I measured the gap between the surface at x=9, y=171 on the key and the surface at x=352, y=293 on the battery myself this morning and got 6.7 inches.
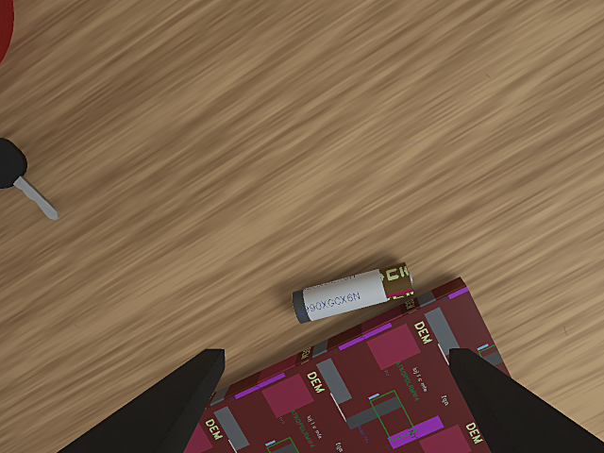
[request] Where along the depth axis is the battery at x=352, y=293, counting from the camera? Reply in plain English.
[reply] 8.8 inches from the camera.
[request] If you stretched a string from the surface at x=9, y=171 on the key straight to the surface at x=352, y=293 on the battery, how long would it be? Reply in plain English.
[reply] It comes to 6.7 inches.
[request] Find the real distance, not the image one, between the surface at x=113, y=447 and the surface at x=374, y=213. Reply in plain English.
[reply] Straight line: 6.5 inches.
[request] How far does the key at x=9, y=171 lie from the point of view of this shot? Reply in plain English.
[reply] 9.6 inches.
